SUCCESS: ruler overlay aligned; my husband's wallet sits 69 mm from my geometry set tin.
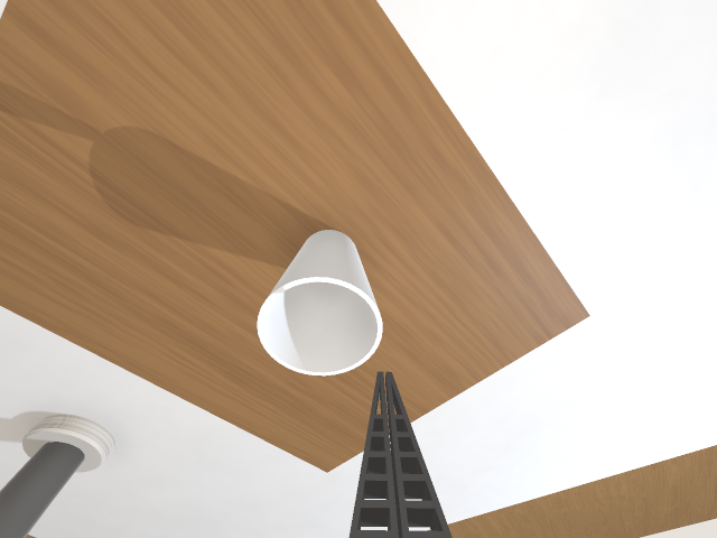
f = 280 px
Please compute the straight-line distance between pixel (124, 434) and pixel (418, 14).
539 mm
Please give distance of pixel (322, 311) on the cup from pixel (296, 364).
56 mm
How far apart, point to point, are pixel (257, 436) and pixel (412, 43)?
452 mm
